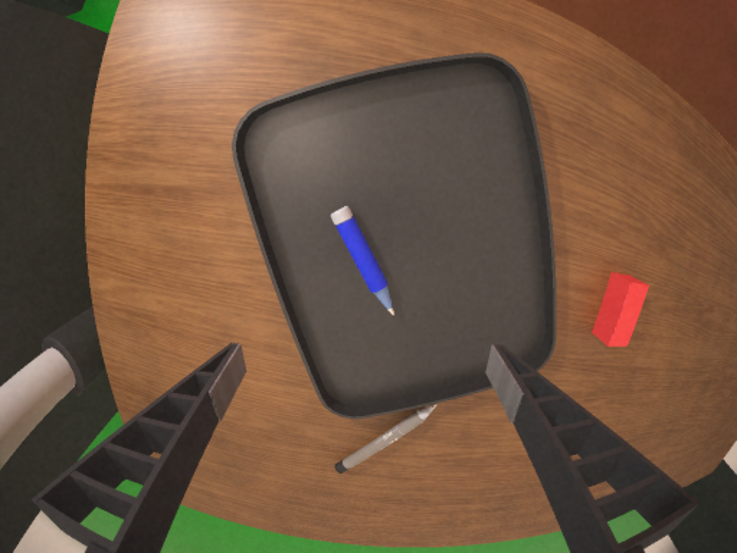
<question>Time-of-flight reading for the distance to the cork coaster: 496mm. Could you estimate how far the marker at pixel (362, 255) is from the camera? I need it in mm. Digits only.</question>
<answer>225</answer>
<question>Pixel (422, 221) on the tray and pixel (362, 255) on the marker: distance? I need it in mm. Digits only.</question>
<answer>52</answer>
